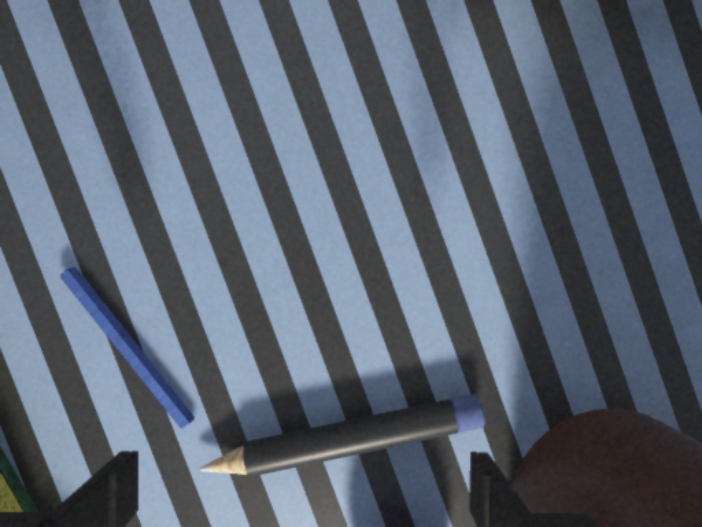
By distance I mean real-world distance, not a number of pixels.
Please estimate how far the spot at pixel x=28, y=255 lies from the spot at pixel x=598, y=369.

Close to 24.6 cm.

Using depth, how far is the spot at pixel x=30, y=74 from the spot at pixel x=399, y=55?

About 15.2 cm apart.

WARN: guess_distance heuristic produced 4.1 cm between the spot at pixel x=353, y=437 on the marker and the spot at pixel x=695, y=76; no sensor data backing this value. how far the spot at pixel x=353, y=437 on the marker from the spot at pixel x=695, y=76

The distance is about 21.1 cm.

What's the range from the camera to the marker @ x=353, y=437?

Estimated at 20.2 cm.

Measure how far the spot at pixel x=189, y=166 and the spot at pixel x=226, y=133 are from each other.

Approximately 2.1 cm.

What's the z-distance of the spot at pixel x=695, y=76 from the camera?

I'd say 21.7 cm.

